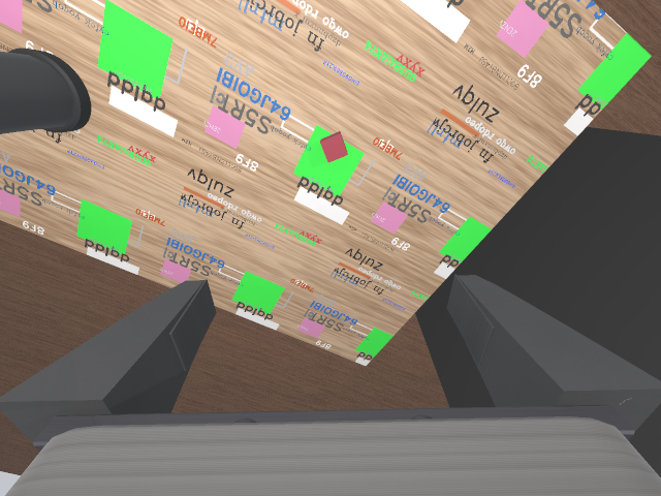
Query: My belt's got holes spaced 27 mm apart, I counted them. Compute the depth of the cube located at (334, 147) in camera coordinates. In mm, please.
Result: 354
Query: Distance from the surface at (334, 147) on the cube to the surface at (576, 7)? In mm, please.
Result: 303
